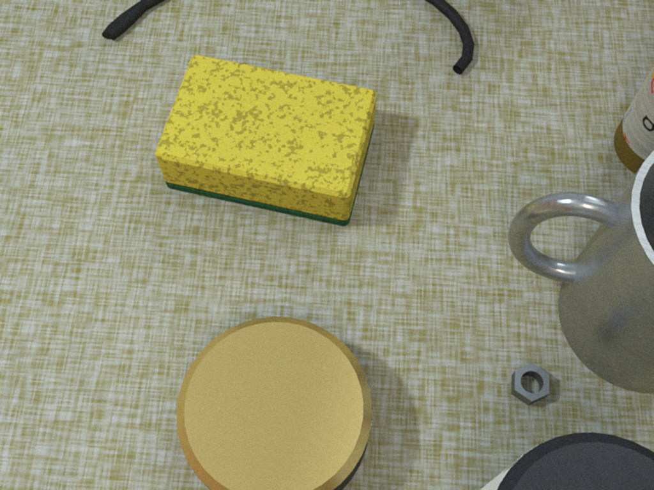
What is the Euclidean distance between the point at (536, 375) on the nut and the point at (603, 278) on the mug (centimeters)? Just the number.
6.8
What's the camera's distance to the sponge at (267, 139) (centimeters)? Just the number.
40.5
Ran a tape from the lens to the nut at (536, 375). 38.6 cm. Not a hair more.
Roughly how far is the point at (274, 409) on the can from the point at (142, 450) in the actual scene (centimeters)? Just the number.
7.3
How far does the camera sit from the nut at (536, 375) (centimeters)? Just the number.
38.6
